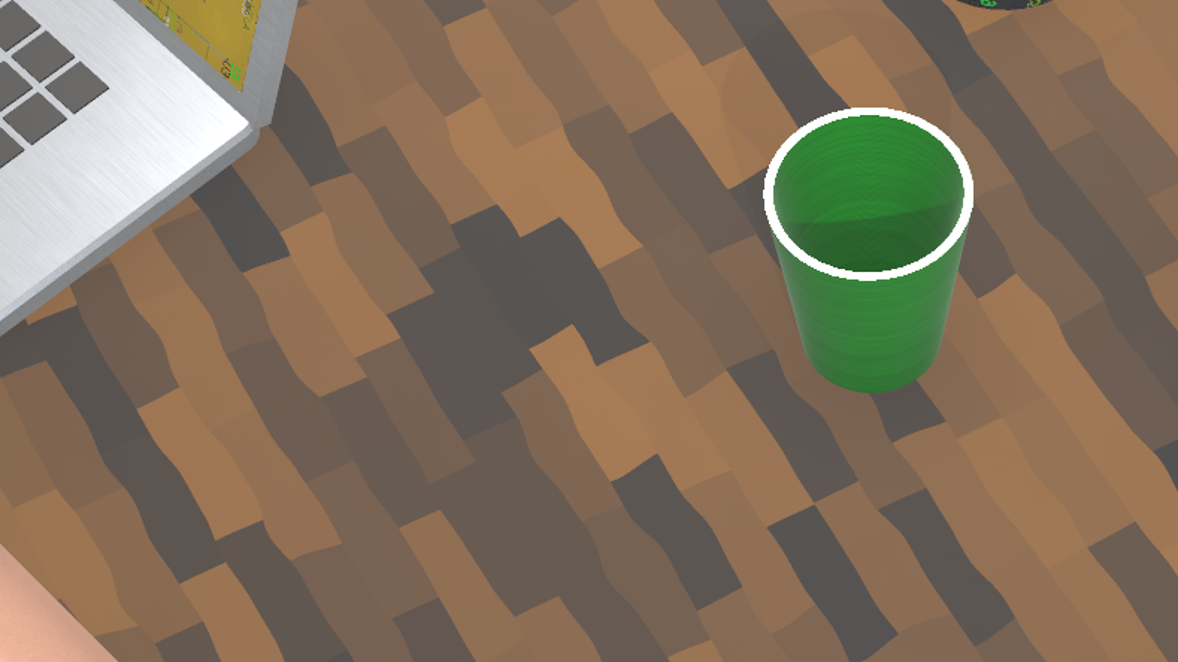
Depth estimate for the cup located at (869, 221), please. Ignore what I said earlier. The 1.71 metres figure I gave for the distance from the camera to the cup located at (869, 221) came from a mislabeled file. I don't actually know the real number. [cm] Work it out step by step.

Physical size ~ 9.7 cm
Opposite edges: (845, 111), (919, 377)
Size in the image = sqrt((919 - 845)**2 + (377 - 111)**2) = 276 px
Focal length ~ 4530 px
Depth = focal length * physical size / size in the image = 4530 * 9.7 / 276 = 159.2 cm
